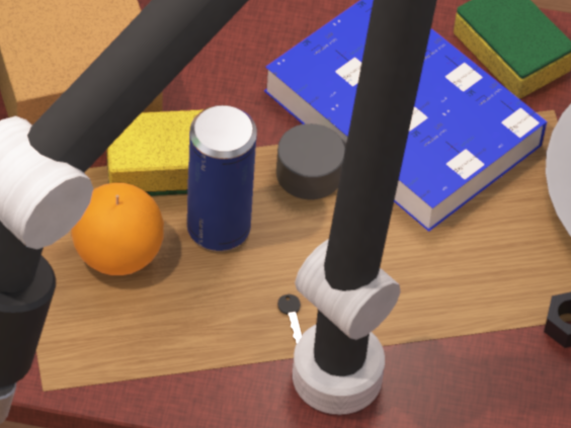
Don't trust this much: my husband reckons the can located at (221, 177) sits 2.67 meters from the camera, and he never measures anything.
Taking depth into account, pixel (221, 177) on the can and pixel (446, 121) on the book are 0.23 meters apart.
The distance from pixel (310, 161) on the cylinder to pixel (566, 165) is 0.22 meters.
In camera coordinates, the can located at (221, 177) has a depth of 2.09 meters.
